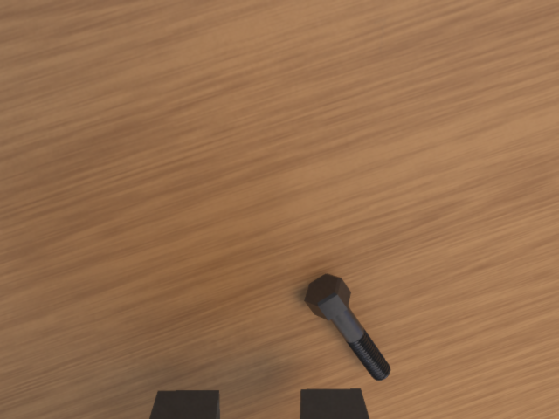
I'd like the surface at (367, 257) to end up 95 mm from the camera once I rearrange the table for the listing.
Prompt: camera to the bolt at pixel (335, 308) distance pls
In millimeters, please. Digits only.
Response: 115

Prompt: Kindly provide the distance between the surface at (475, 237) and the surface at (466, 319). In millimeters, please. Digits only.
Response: 27

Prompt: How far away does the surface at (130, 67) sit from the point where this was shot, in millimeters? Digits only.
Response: 93

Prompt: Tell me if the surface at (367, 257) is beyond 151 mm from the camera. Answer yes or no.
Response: no

